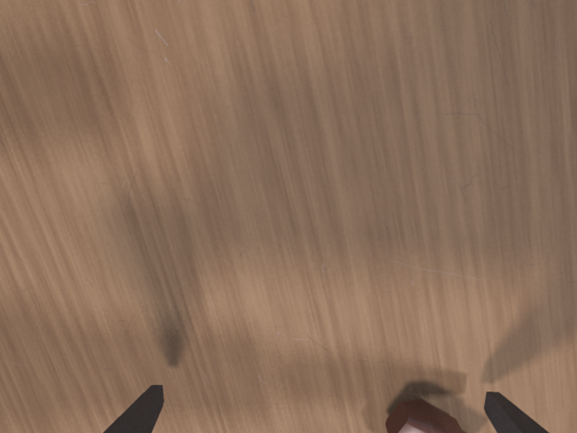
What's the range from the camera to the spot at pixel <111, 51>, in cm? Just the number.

10.9

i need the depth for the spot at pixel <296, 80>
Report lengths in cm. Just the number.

10.8

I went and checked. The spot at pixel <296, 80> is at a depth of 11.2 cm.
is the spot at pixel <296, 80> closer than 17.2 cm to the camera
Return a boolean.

True

